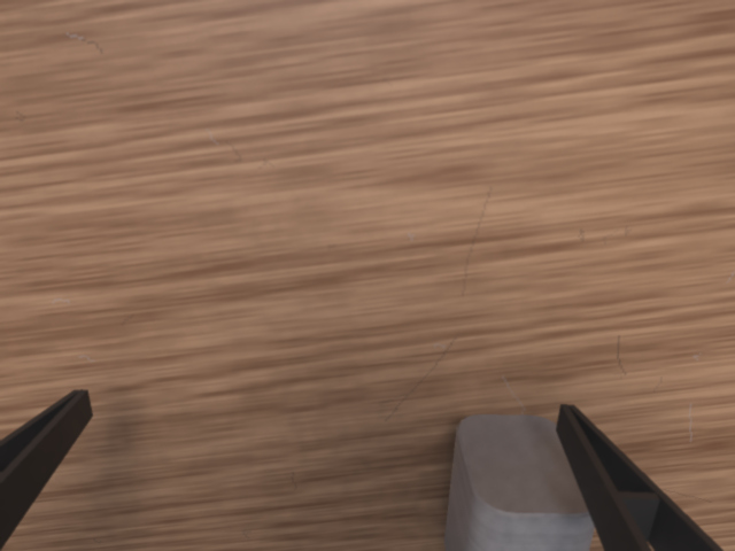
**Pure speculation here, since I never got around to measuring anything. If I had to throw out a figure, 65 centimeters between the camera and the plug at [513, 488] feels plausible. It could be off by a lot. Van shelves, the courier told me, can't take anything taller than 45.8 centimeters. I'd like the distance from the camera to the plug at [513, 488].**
~12.8 centimeters

